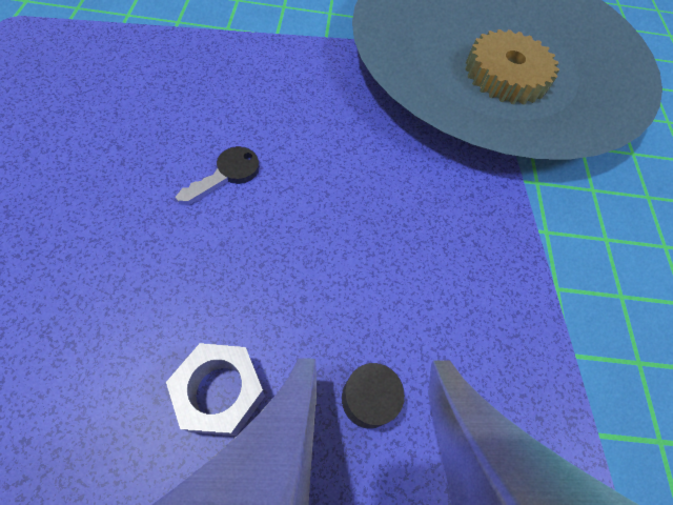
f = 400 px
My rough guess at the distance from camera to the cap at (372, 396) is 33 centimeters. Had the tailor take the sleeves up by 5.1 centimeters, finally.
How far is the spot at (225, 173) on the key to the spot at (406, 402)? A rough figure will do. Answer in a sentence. Between the spot at (225, 173) on the key and the spot at (406, 402), the distance is 12 centimeters.
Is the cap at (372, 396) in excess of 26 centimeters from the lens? no
